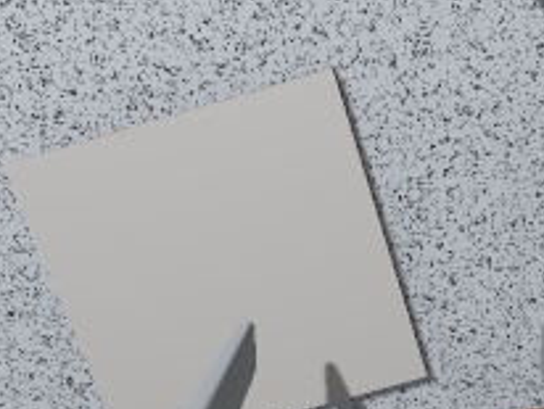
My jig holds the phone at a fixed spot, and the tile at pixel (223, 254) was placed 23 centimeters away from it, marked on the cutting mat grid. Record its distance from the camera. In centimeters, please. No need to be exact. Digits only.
23
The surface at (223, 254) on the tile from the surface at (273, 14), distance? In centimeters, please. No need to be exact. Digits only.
8
